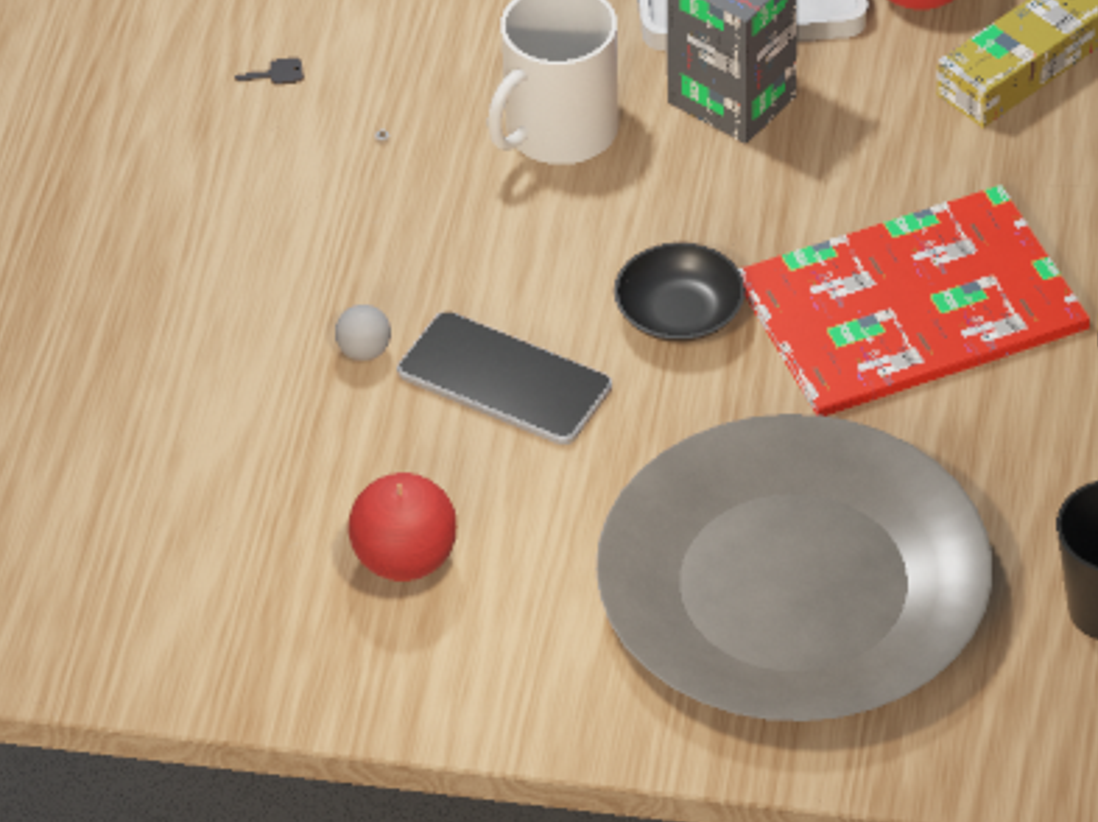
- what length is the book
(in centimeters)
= 21
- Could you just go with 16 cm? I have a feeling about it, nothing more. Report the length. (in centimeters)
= 21
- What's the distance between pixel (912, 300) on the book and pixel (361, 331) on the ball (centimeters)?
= 39
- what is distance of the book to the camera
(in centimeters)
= 328
